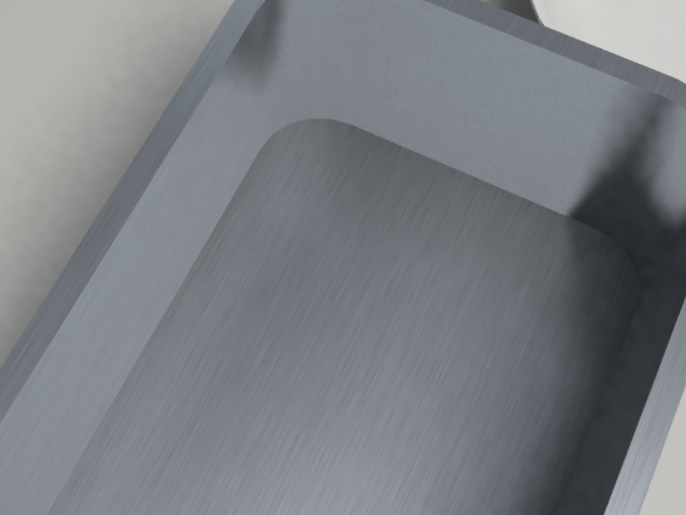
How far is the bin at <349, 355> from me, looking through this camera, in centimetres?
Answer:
Roughly 35.3 centimetres.
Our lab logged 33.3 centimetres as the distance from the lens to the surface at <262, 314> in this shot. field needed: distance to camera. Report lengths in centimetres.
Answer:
33.3 centimetres.
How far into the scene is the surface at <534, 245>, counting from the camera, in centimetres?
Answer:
Roughly 34.9 centimetres.
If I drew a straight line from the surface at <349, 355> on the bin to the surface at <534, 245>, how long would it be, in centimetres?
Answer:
Roughly 6.8 centimetres.
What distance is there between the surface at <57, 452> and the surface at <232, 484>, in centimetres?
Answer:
Roughly 5 centimetres.
